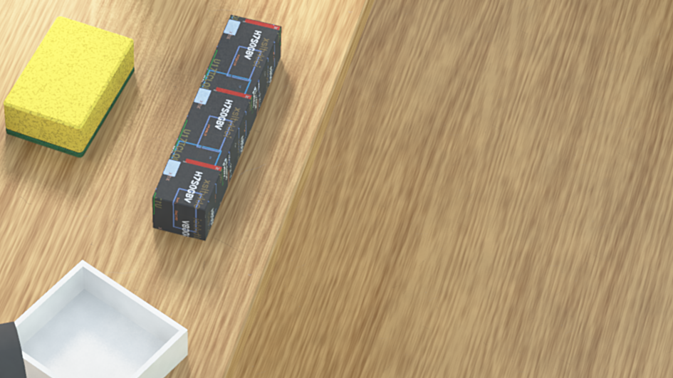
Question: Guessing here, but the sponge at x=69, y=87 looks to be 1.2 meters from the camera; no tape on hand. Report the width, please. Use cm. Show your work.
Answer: Depth ≈ 244.0 cm
Opposite edges: (29, 62), (110, 110)
Span in the image = √((110 - 29)² + (110 - 62)²) = 94 px
Focal length ≈ 2930 px
Physical span = depth × span in the image / focal length = 244.0 × 94 / 2930 = 7.8 cm
